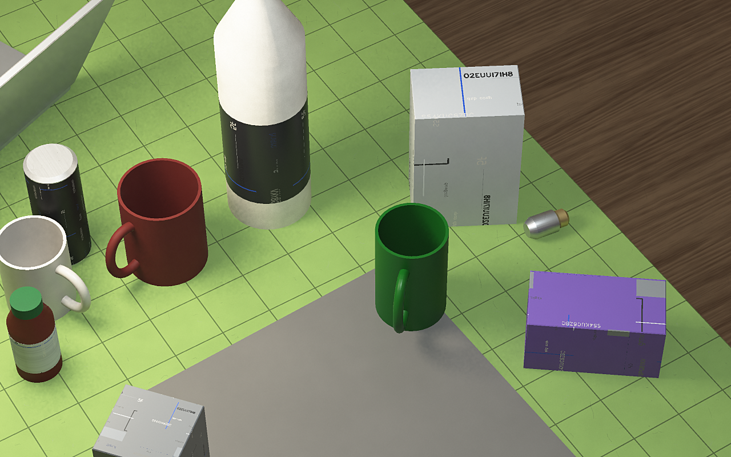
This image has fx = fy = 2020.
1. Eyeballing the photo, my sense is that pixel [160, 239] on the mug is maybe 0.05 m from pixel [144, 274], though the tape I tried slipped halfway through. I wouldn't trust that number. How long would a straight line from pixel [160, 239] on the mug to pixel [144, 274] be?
0.06 m
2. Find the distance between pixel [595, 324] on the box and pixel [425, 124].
0.26 m
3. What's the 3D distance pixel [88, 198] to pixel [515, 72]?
0.47 m
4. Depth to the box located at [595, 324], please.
1.91 m
